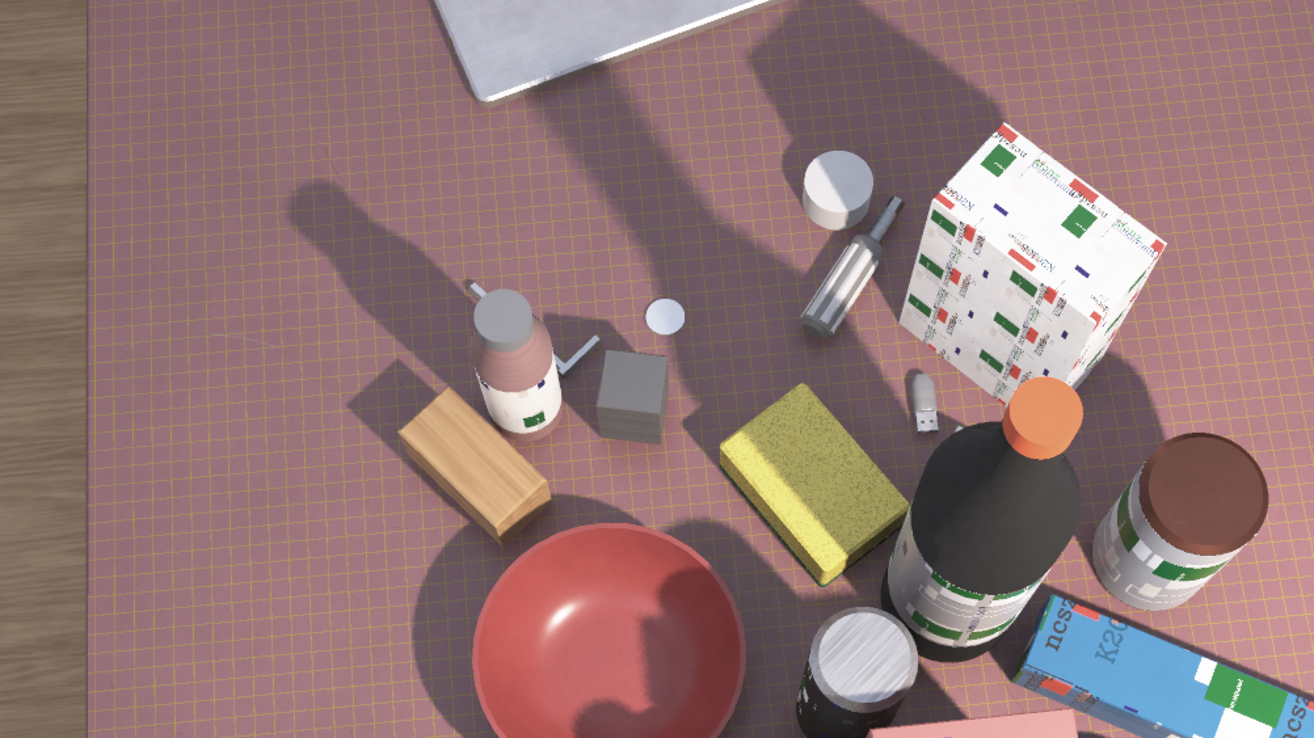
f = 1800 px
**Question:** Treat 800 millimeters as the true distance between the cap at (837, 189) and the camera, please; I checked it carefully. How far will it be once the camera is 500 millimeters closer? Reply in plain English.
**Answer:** It works out to 300 millimeters.

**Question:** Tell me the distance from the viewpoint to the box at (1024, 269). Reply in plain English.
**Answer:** The camera is 678 millimeters from the box at (1024, 269).

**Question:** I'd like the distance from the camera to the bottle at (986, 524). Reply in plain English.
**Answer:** It's 605 millimeters away.

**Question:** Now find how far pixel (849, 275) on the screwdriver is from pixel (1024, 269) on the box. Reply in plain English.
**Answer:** It comes to 126 millimeters.

